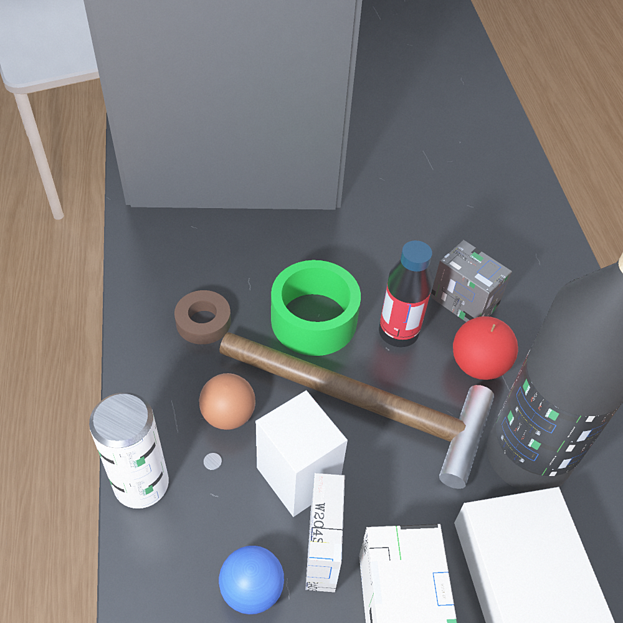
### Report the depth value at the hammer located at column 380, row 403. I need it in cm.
79.3

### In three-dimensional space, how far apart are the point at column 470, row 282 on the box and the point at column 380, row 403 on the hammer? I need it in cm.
17

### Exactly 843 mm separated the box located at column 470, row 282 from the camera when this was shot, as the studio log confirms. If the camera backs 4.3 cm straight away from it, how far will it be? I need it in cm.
88.6

